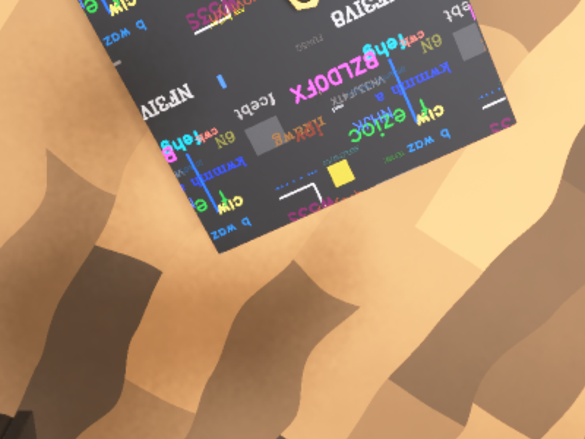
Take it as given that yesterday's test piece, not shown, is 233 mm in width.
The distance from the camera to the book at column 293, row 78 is 337 mm.
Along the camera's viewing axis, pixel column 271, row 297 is 396 mm out.
